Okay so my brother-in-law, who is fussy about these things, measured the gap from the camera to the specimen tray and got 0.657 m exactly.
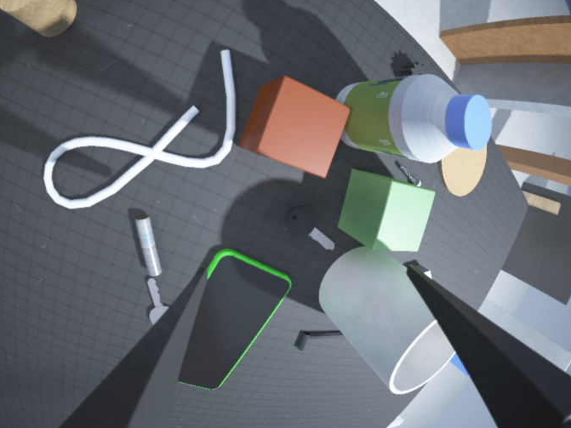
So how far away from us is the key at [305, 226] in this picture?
0.23 m
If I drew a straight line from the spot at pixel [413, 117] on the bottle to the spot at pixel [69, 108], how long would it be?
0.216 m
